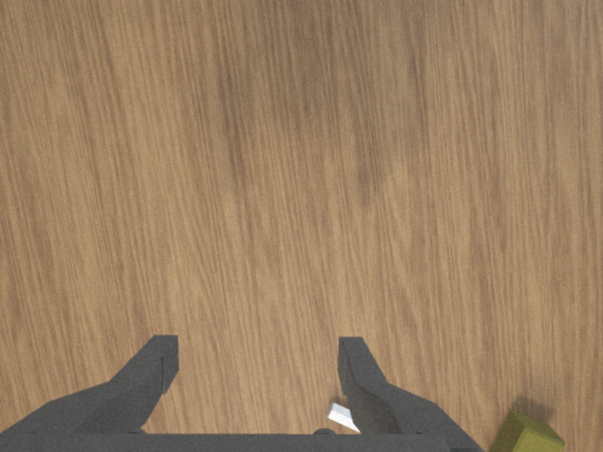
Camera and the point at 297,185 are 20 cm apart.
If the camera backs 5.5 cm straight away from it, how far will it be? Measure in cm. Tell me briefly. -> That comes to 25.5 cm.
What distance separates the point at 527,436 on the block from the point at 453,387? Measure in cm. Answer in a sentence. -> In the real scene, the point at 527,436 on the block and the point at 453,387 are separated by 4 cm, point to point.
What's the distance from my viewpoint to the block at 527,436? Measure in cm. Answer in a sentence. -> The camera is separated from the block at 527,436 by 19.2 cm.
